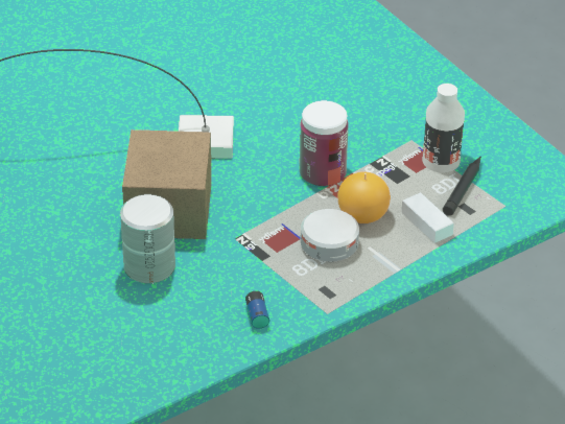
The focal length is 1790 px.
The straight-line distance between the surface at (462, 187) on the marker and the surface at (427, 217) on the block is 0.1 m.
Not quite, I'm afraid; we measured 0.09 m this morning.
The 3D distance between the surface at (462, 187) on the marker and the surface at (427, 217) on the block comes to 0.09 m.
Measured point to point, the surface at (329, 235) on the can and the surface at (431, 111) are 0.25 m apart.
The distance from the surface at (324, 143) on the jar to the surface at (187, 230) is 0.22 m.
